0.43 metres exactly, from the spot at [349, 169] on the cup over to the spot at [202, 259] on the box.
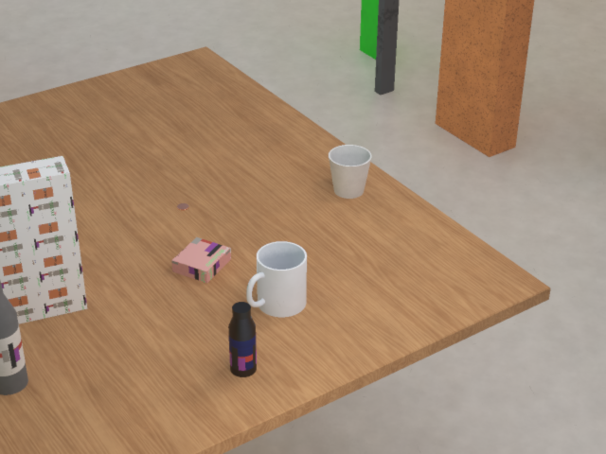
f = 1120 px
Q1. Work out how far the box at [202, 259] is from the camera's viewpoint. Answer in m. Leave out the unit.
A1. 2.38

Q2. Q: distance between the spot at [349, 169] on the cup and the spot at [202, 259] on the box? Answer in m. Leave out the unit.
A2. 0.43

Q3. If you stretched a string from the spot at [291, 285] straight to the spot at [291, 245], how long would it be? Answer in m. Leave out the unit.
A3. 0.1

